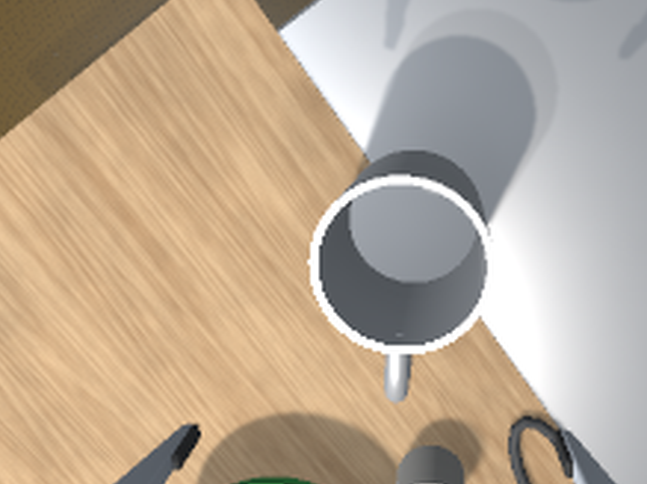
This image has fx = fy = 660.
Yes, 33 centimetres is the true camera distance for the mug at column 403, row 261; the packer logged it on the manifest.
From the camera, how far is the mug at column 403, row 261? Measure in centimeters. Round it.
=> 33
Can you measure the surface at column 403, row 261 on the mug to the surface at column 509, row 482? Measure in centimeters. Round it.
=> 14
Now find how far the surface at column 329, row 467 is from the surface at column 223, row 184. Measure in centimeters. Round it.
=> 17
